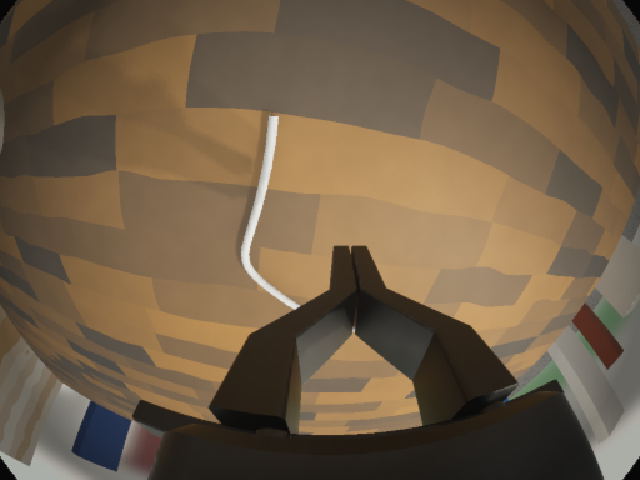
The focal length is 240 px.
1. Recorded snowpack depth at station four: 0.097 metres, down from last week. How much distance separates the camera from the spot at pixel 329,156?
about 0.121 metres
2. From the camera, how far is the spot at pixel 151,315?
about 0.175 metres
